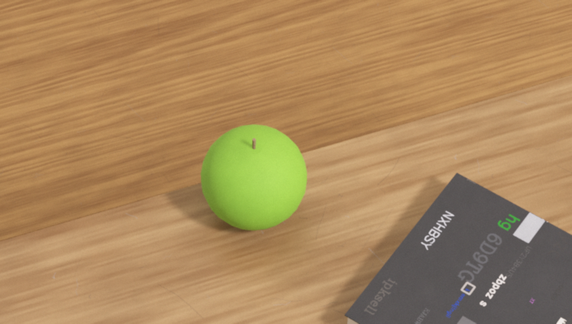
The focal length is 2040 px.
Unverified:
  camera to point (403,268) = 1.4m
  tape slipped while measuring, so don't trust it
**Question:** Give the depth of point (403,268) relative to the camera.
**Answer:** Roughly 1.48m.

